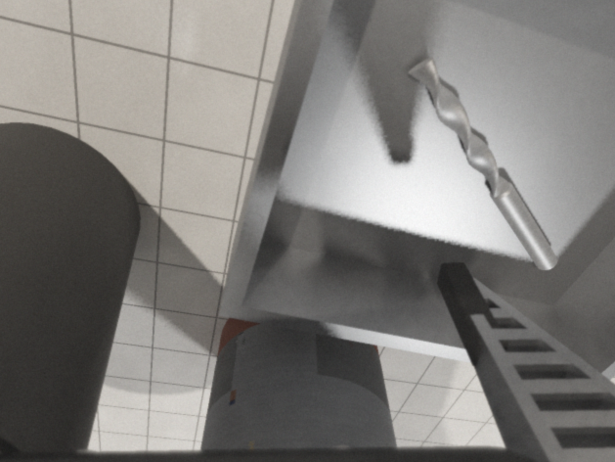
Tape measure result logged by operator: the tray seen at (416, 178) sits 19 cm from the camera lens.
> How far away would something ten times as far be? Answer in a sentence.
That comes to 190 cm.
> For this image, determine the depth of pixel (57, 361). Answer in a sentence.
Measured from the camera, pixel (57, 361) is 11 cm away.
